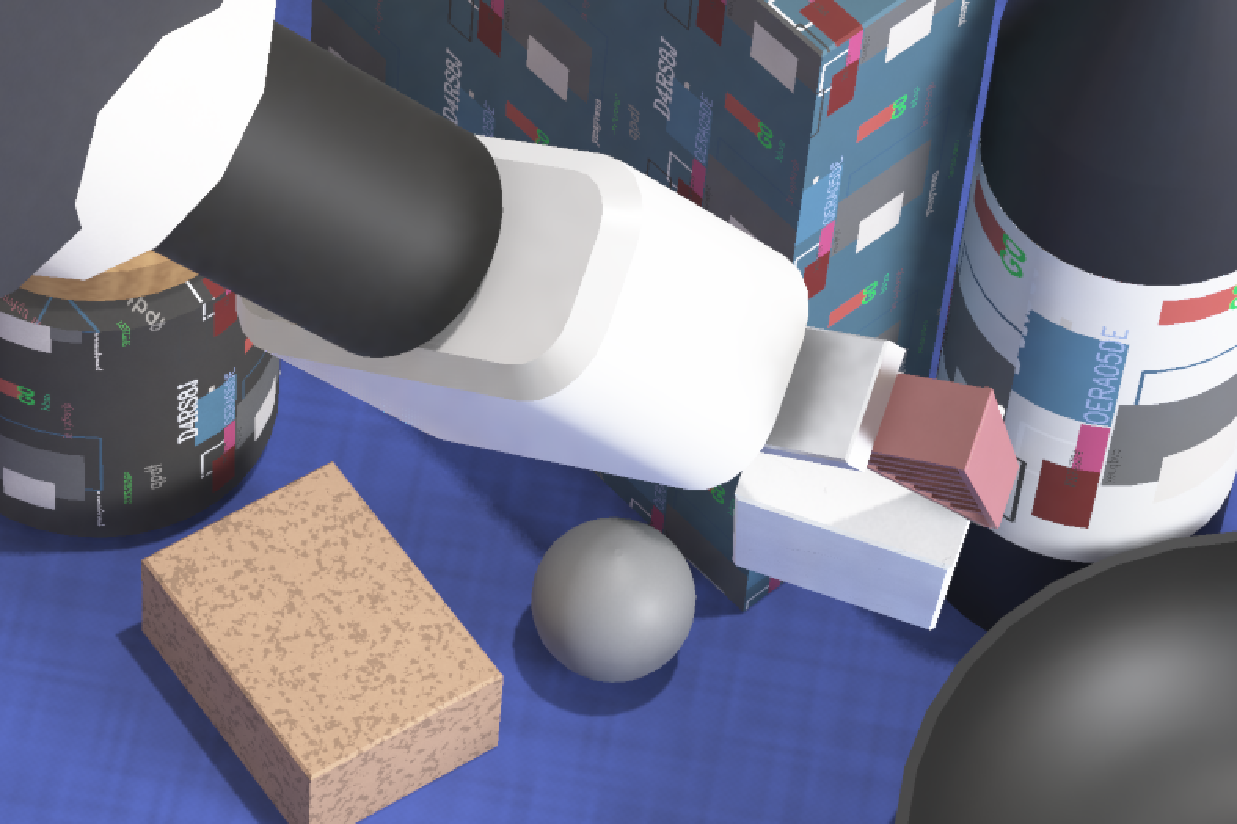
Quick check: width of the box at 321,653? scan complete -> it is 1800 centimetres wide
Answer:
That 1800 centimetres doesn't fit this picture. I'd estimate 6 centimetres.
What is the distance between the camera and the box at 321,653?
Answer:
139 centimetres
